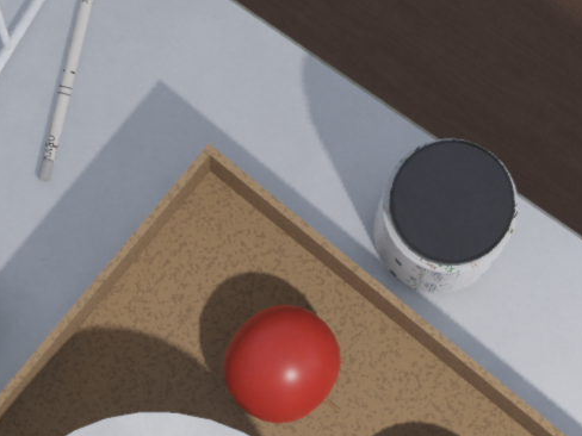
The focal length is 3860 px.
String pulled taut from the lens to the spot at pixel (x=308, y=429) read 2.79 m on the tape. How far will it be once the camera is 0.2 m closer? 2.59 m
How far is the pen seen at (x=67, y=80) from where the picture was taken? roughly 2.81 m
